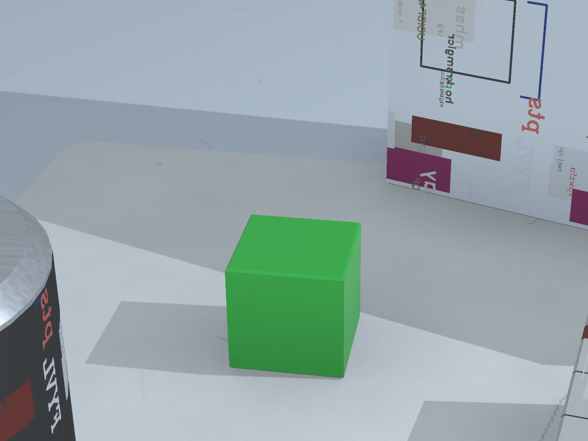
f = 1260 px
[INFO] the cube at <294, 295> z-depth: 37 centimeters
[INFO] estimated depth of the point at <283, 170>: 51 centimeters
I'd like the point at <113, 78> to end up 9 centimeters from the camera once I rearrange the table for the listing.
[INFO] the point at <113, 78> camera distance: 60 centimeters
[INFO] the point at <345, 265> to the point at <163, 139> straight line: 19 centimeters
